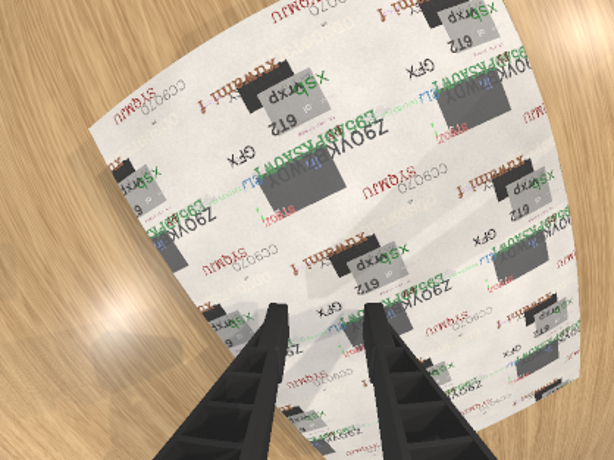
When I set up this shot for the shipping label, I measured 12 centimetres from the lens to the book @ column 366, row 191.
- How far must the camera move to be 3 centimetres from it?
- That would be 9 centimetres.
